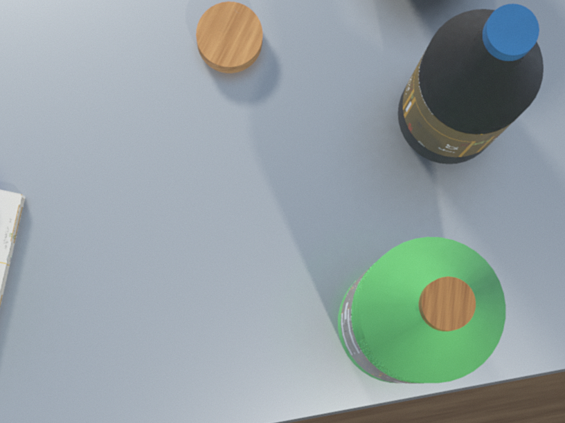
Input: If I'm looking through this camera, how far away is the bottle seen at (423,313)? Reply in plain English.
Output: The depth is 927 mm.
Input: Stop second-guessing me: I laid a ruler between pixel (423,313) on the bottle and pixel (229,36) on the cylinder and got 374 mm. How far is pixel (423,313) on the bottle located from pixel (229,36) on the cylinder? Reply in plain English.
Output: No need to estimate: it's 374 mm.
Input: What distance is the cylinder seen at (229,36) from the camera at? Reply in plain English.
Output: That's 1231 mm.
